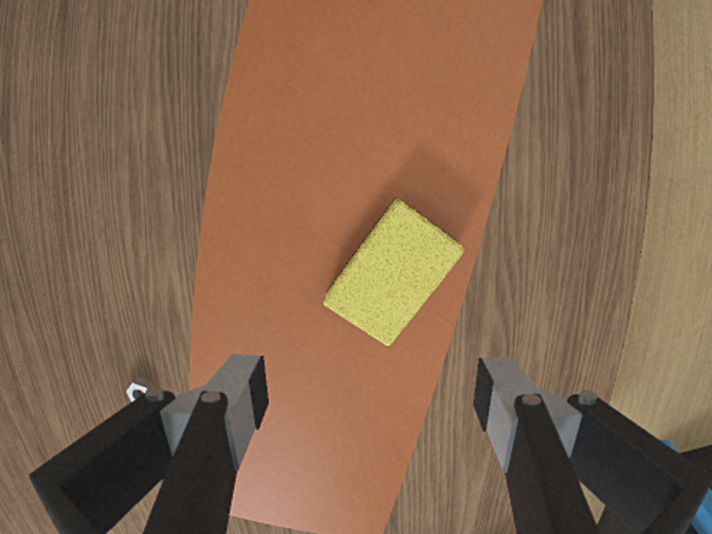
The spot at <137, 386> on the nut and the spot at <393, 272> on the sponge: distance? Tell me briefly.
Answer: Around 0.265 m.
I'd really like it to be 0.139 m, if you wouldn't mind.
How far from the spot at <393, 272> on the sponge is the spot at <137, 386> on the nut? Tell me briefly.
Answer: About 0.265 m, straight-line.
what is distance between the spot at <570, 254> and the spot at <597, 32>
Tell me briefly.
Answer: 0.192 m or so.
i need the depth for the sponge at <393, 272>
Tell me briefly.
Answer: Roughly 0.316 m from the viewpoint.
